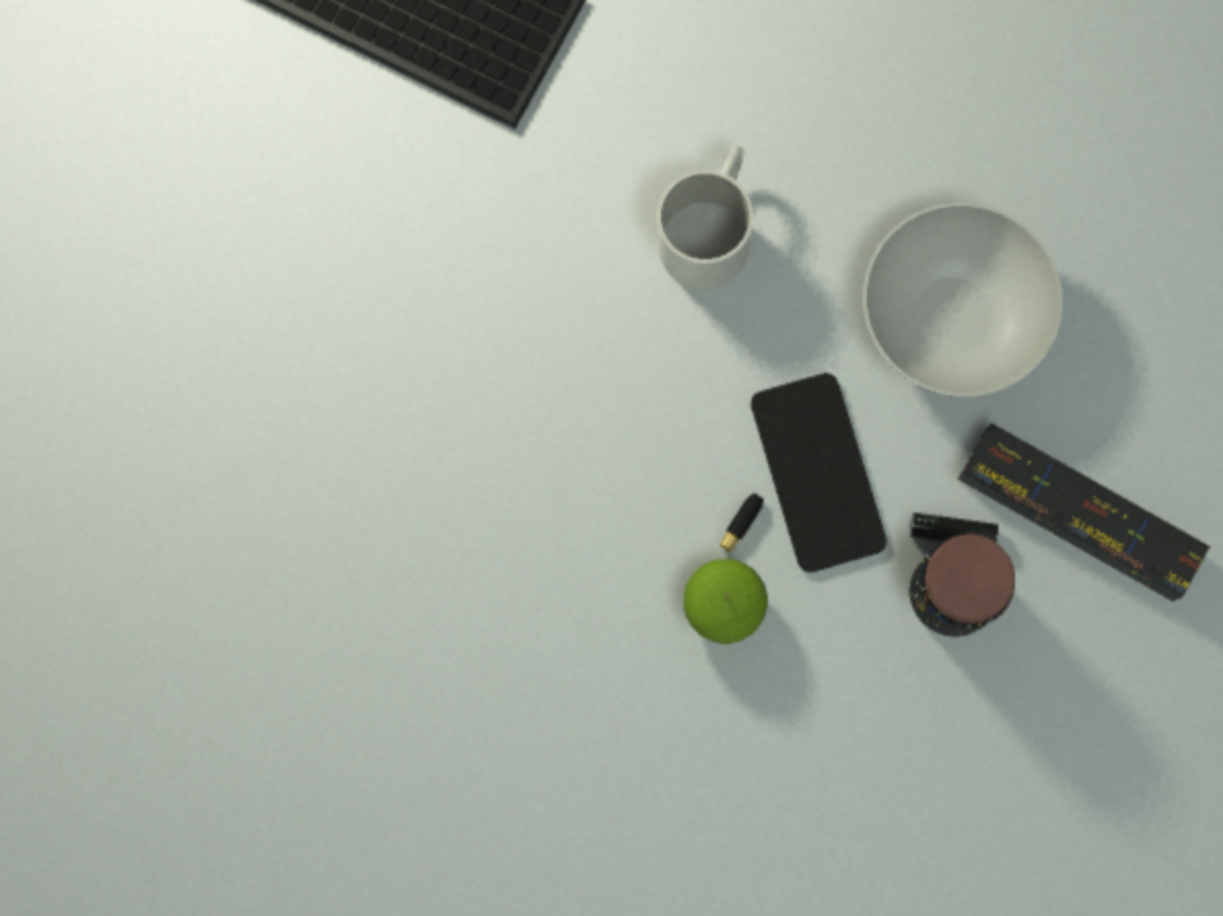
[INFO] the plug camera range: 1.67 m
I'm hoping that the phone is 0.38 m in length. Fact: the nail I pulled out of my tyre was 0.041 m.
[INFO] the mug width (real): 0.08 m
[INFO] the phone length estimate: 0.15 m
